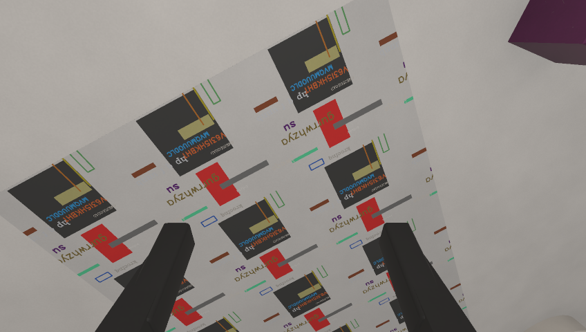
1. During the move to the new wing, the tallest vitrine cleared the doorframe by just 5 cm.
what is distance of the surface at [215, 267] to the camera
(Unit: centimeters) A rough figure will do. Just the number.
17
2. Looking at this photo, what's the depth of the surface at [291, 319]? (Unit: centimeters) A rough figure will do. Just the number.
21
